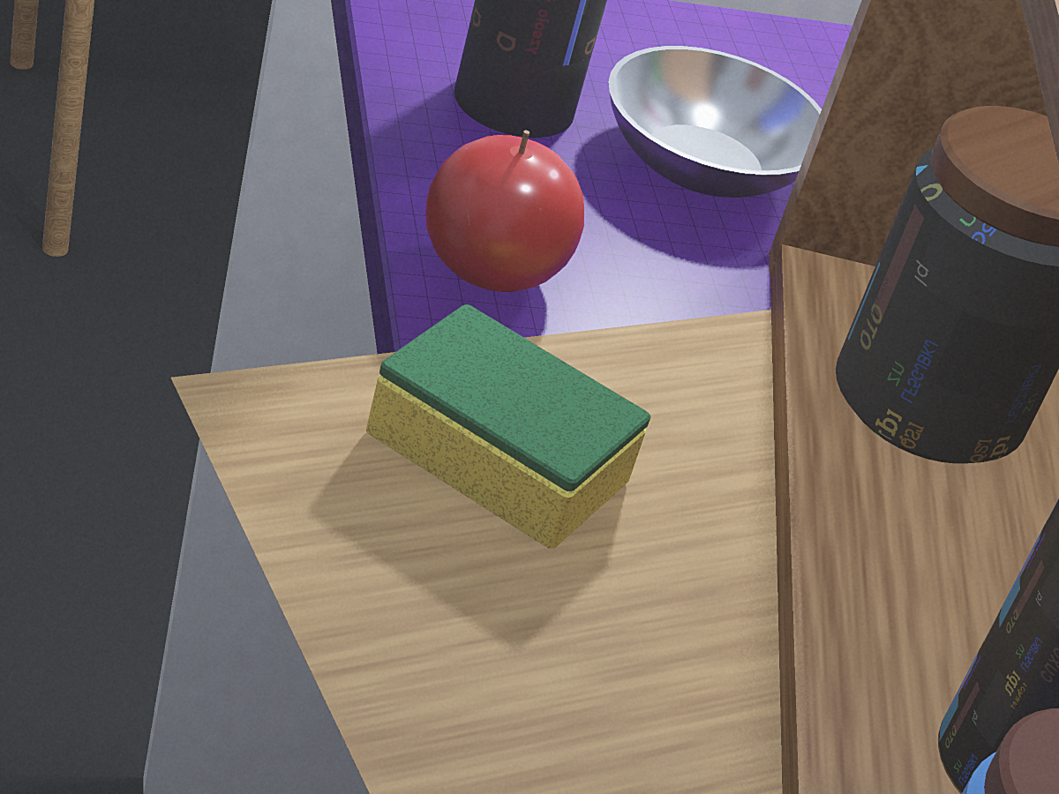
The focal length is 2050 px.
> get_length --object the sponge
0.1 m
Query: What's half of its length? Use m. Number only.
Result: 0.05
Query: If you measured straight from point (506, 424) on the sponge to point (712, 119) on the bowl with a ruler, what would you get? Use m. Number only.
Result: 0.32
